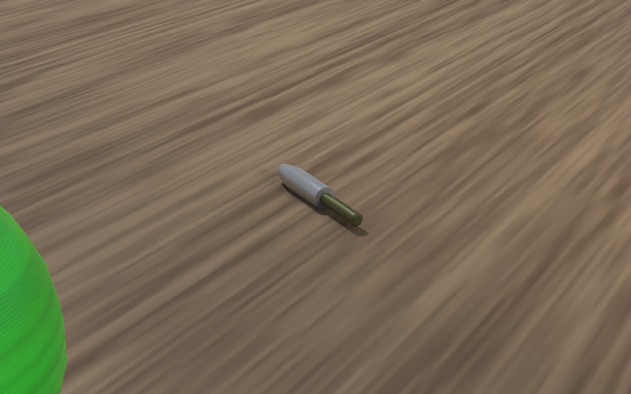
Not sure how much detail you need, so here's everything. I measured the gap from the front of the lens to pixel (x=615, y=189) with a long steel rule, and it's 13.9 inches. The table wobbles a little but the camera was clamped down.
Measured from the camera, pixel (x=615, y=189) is 13.9 inches away.
